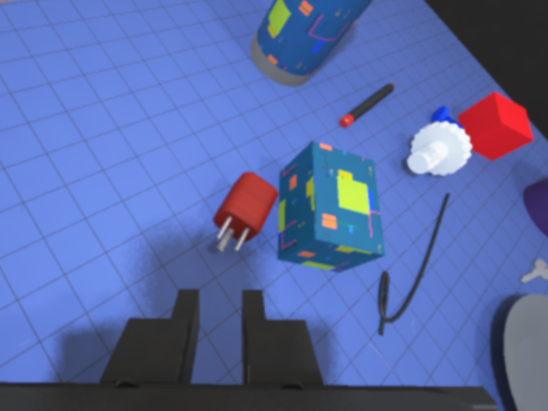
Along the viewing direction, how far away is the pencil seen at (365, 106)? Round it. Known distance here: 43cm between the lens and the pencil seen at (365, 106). 43cm.
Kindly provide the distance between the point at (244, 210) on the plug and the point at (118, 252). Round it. About 9cm.
